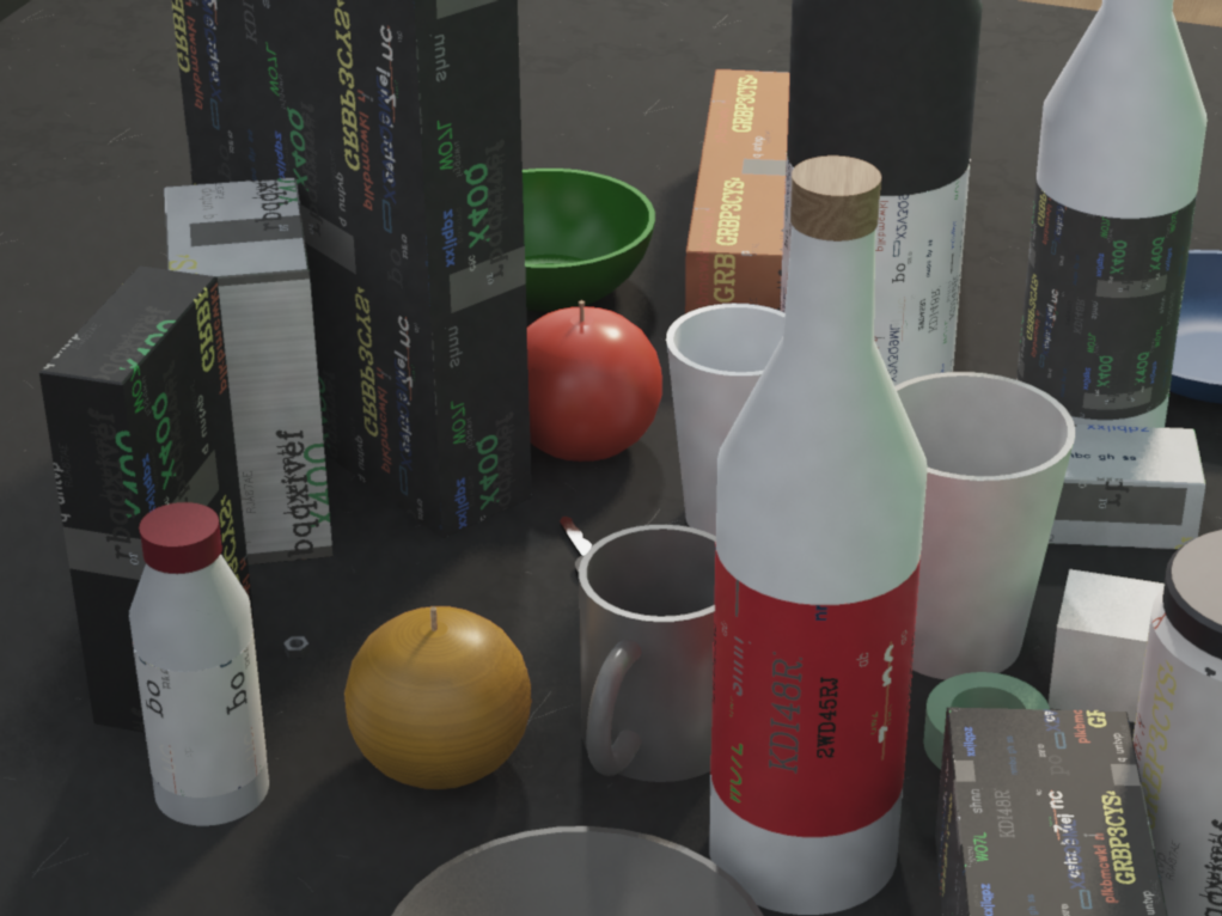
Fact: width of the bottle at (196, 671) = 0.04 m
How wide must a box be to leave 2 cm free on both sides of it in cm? 8 cm
